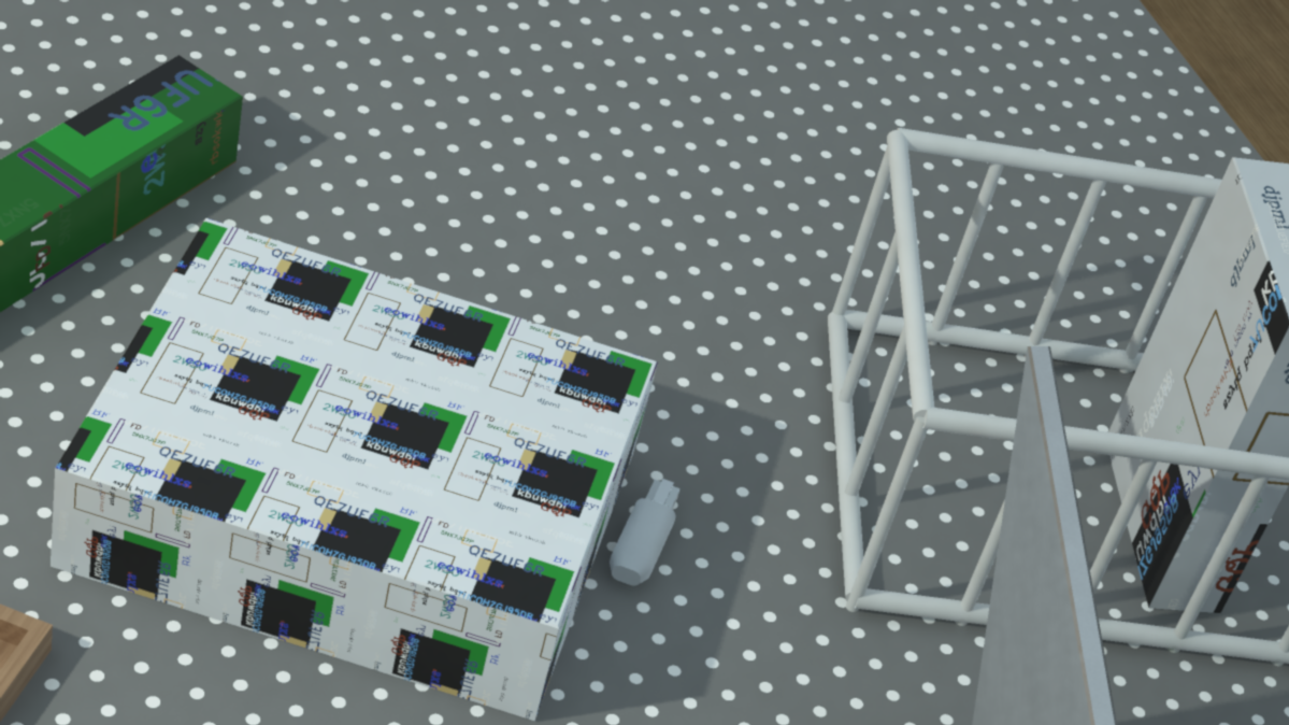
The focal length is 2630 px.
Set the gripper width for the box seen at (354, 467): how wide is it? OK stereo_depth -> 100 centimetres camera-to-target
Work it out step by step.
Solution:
Depth = 100.0 cm (your figure)
Edge pixels: (105, 384), (600, 542)
Span in pixels = √((600 − 105)² + (542 − 384)²) = 520 px
True span = depth × span in pixels ÷ focal length = 100.0 × 520 ÷ 2630 = 19.8 cm
